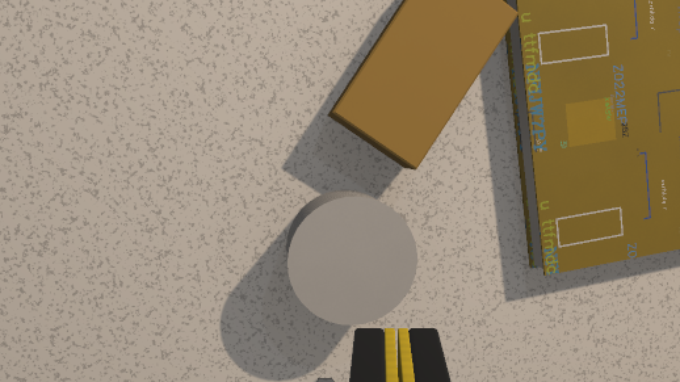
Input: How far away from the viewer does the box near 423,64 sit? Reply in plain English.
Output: Estimated at 8.1 in.
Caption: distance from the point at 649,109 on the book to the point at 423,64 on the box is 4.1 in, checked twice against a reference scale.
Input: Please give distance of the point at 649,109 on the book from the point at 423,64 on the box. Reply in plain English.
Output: 4.1 in, going by the figure you gave.
